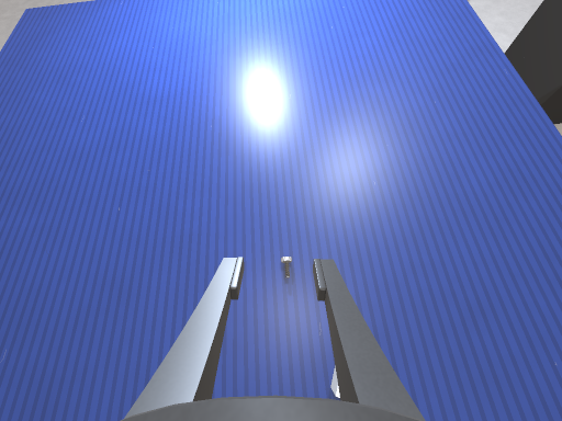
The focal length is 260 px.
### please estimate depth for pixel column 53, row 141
Pixel column 53, row 141 sits about 0.396 m away.

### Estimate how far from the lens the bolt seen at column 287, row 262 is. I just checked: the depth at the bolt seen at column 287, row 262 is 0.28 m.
0.28 m from the camera.

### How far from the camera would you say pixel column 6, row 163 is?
The camera is 0.377 m from pixel column 6, row 163.

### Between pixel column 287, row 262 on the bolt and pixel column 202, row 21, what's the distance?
It comes to 0.504 m.

